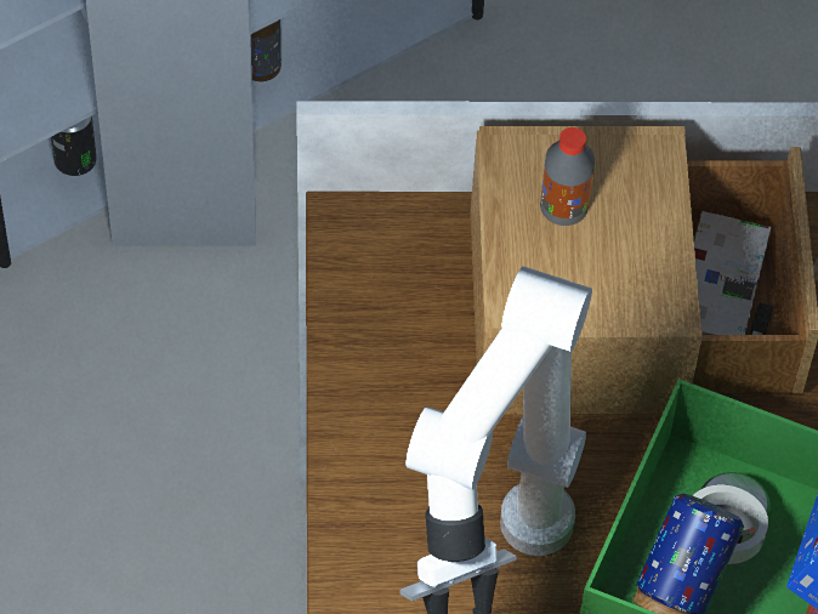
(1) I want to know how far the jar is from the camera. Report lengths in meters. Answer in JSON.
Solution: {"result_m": 3.28}
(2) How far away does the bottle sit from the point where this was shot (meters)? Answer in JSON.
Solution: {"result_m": 3.37}
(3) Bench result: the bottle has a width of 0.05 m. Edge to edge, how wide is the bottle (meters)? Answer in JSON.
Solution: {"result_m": 0.05}
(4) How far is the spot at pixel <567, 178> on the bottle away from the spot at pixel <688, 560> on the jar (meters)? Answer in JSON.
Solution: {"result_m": 0.43}
